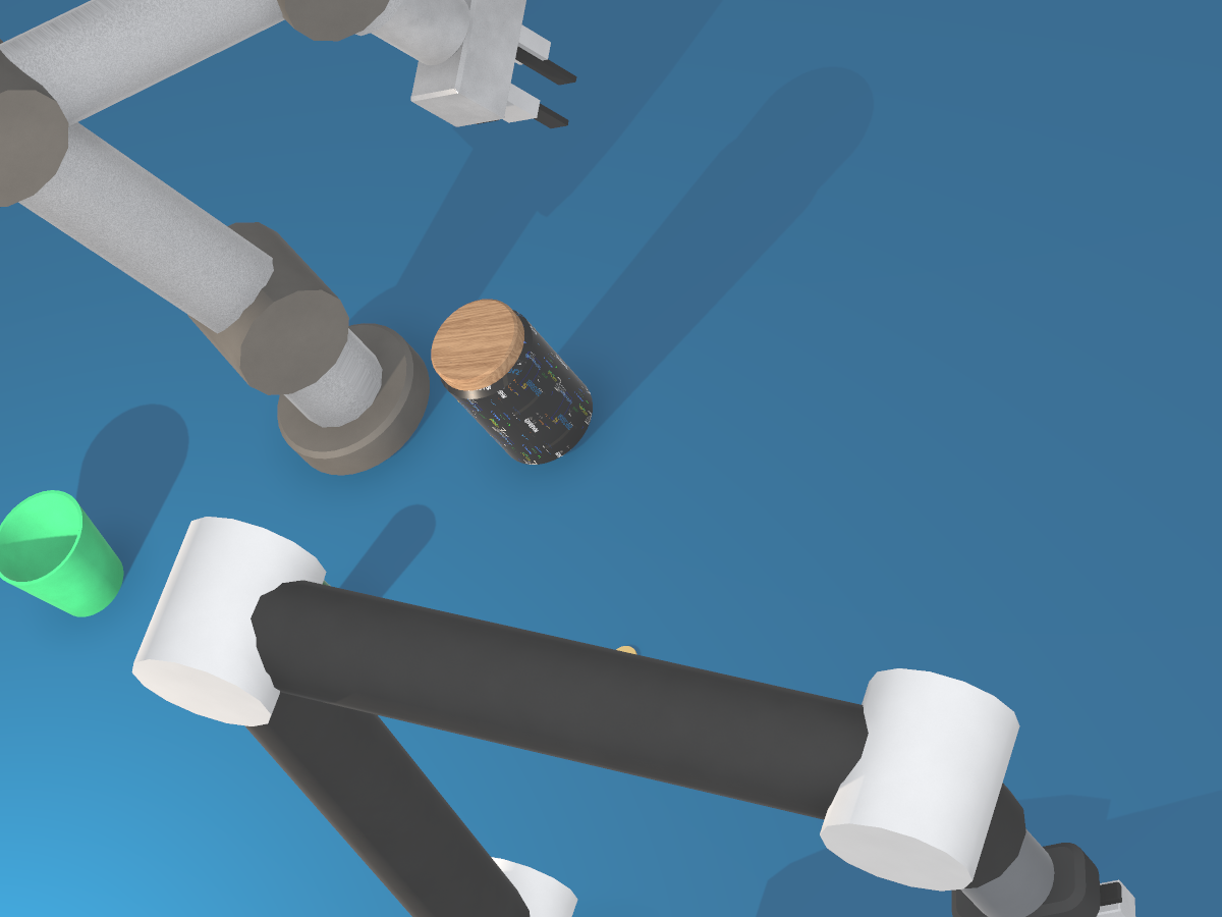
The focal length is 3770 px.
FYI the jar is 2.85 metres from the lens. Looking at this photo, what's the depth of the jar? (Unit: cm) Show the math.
Depth = 285.0 cm (as stated)
No estimate is needed, so the answer is 285.0 cm.
